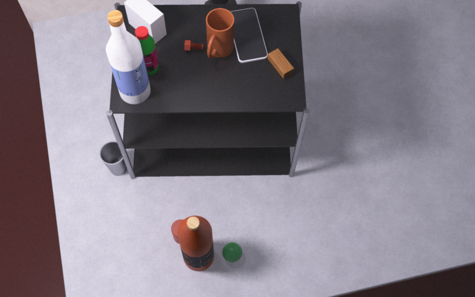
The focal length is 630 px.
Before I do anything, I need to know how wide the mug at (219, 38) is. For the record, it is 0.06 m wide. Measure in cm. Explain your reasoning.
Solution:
Real size = 6.0 cm (given)
No estimate is needed, so the answer is 6.0 cm.
